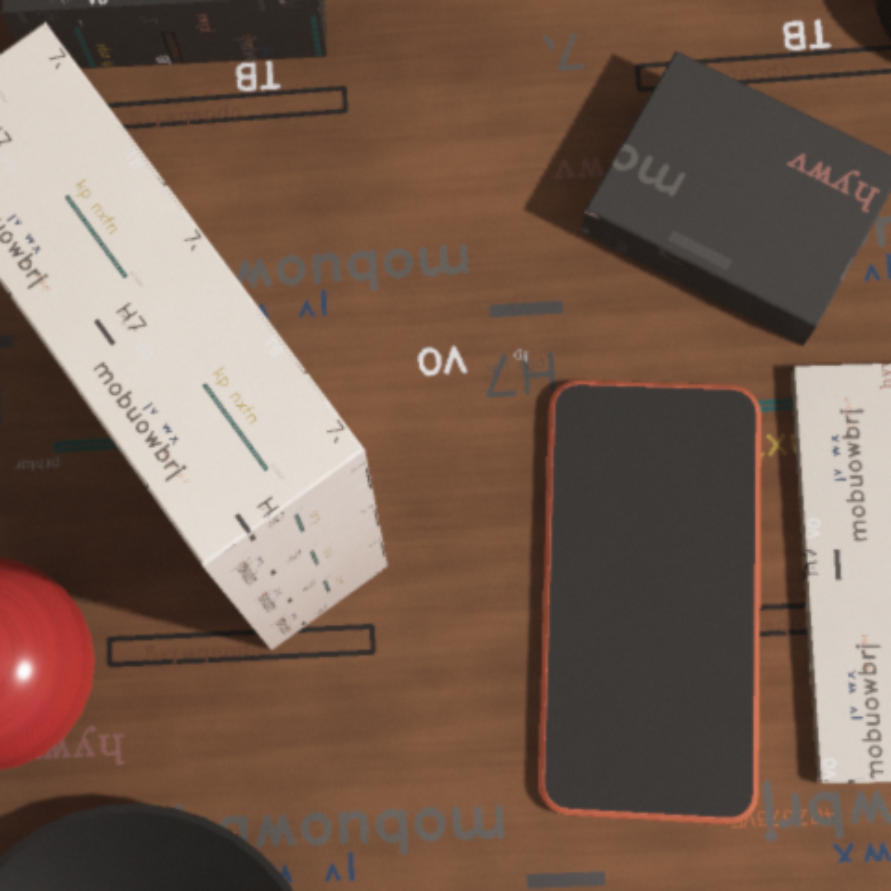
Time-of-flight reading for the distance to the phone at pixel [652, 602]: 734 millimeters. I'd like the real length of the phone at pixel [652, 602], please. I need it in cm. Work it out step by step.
Depth ~ 73.4 cm, as given
Opposite edges: (647, 819), (659, 383)
Size in the image = sqrt((659 - 647)**2 + (819 - 383)**2) = 436 px
Focal length ~ 2020 px
Real size = depth * size in the image / focal length = 73.4 * 436 / 2020 = 15.8 cm
